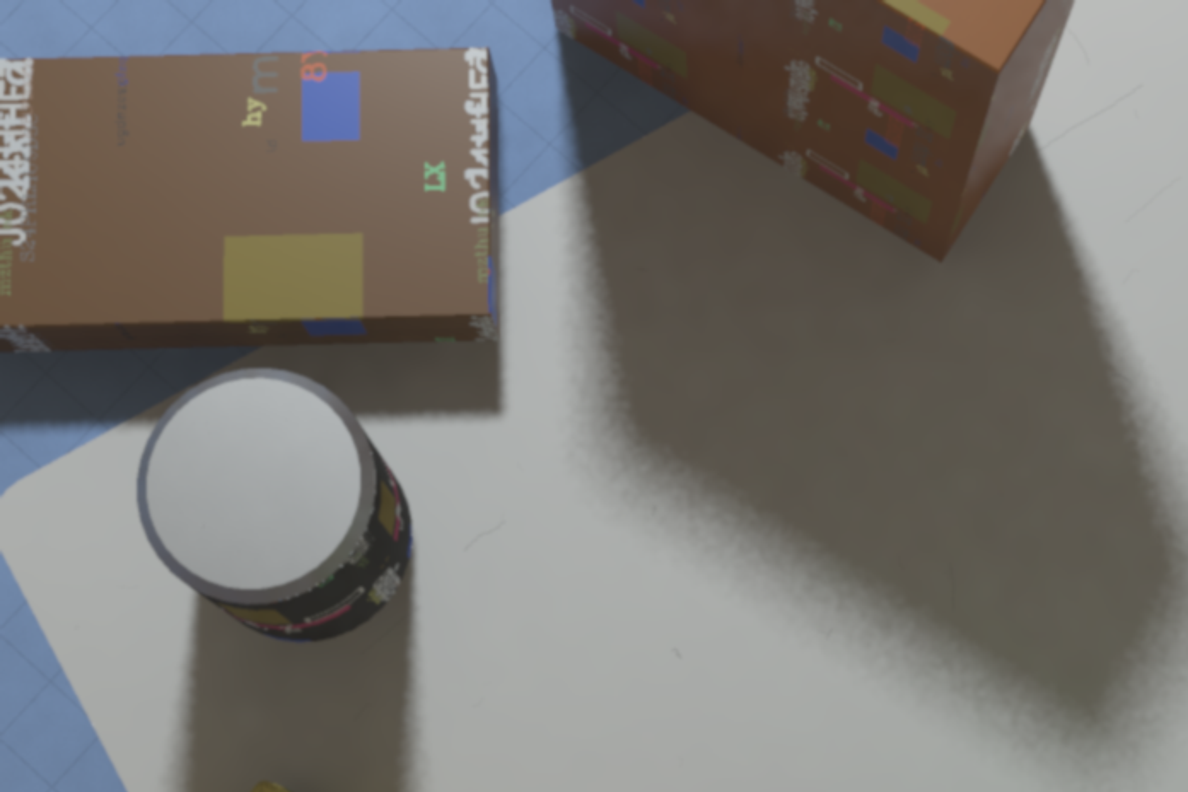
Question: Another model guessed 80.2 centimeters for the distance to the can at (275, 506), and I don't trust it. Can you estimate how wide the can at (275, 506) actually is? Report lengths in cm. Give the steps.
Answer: Distance from the camera ≈ 83.2 cm
Endpoints: (208, 598), (349, 410)
Size in the image = √((349 − 208)² + (598 − 410)²) = 235 px
Focal length ≈ 2700 px
Real size = distance from the camera × size in the image / focal length = 83.2 × 235 / 2700 = 7.2 cm
